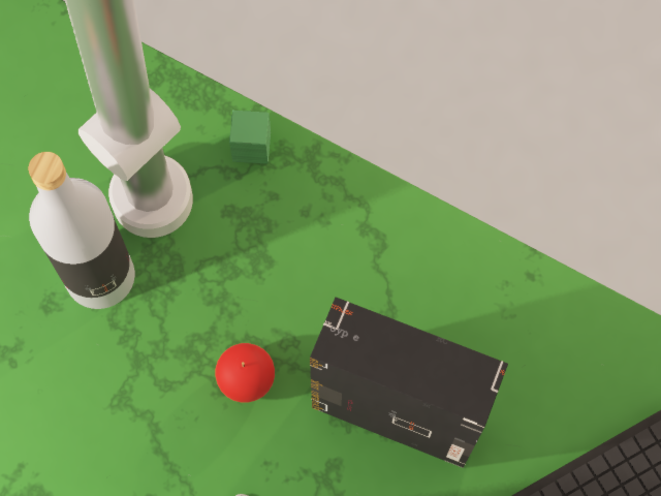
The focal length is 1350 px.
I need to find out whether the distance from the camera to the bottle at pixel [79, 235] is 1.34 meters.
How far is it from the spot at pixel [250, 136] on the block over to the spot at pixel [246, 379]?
0.27 meters.

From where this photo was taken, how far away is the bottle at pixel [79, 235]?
1.27 meters.

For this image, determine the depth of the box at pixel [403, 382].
1.21 meters.

